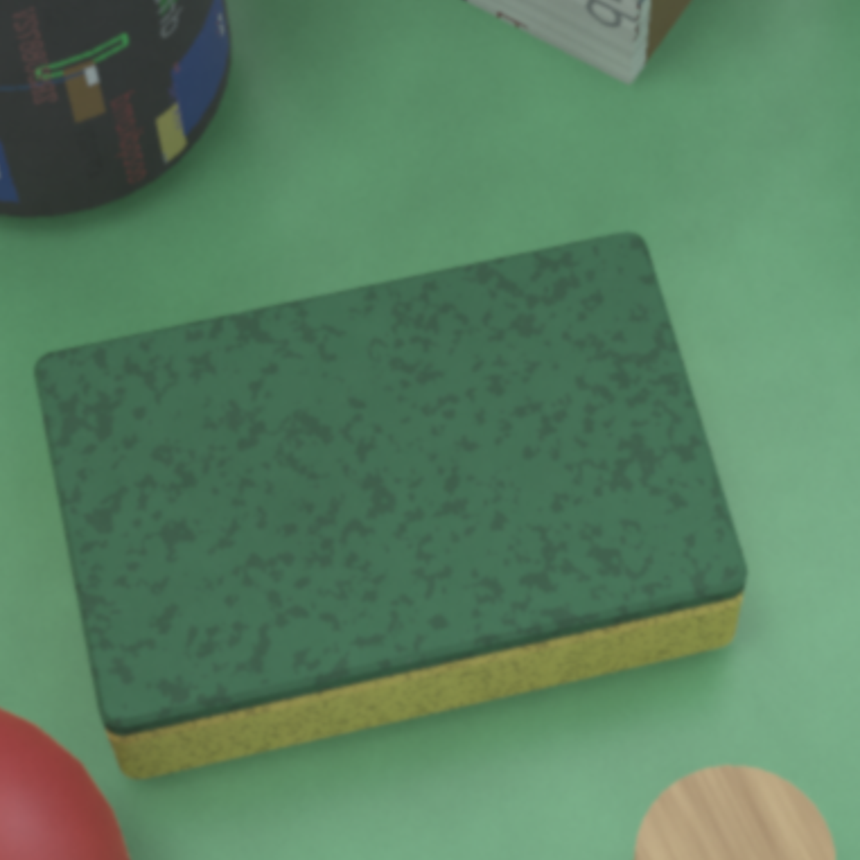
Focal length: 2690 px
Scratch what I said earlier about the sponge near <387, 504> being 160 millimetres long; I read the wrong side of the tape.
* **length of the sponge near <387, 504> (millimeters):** 102
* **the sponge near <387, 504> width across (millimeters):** 70
